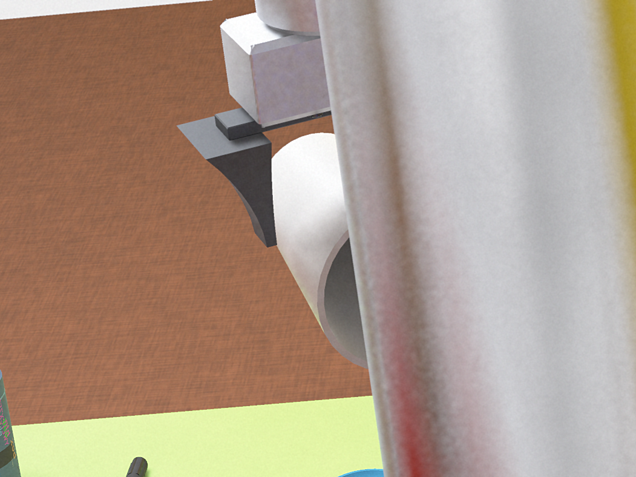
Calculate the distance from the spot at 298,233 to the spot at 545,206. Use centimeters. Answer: 47.7cm
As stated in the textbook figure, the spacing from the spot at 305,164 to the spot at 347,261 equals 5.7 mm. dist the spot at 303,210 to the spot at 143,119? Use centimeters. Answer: 343.9cm
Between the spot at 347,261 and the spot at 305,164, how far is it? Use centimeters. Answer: That 5.7 mm doesn't fit this picture. I'd estimate 5.7cm.
